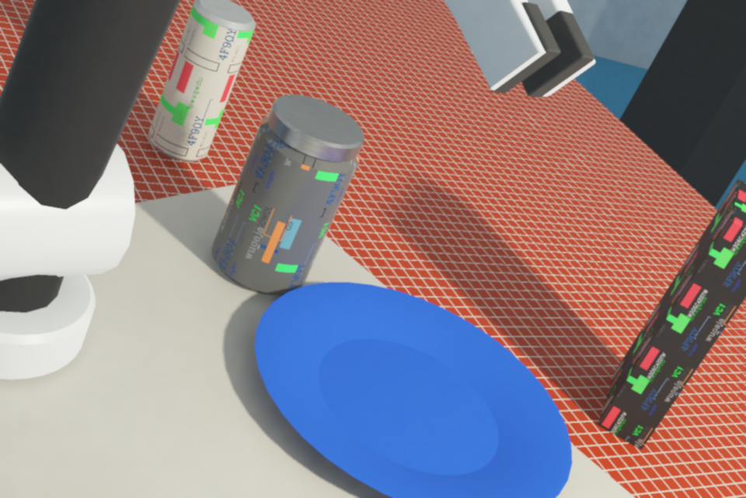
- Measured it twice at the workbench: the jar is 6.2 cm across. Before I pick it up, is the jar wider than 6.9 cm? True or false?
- false
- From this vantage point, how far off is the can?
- 80.9 cm
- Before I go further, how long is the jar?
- 12.5 cm
